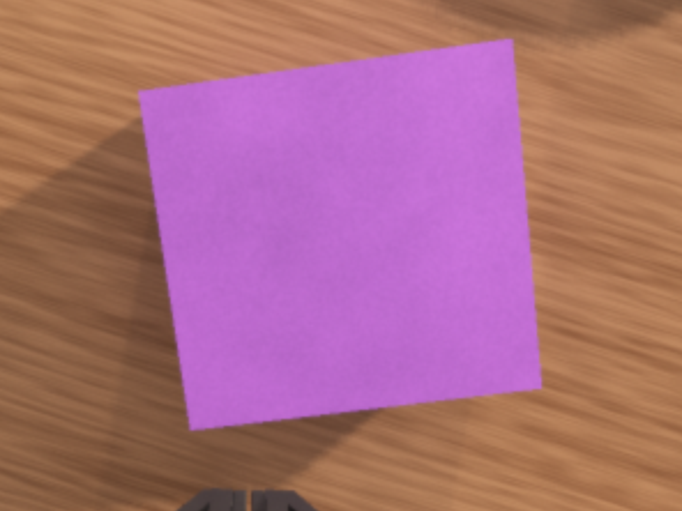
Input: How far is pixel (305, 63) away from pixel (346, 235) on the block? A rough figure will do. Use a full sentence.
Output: The direct distance between pixel (346, 235) on the block and pixel (305, 63) works out to 2 inches.
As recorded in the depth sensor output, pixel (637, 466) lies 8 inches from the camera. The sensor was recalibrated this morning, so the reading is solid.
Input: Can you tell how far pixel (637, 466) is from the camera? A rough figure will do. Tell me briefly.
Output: Pixel (637, 466) sits 8 inches from the camera.
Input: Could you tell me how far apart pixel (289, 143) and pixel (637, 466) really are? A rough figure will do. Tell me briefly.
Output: Going straight from pixel (289, 143) to pixel (637, 466) covers 4 inches.
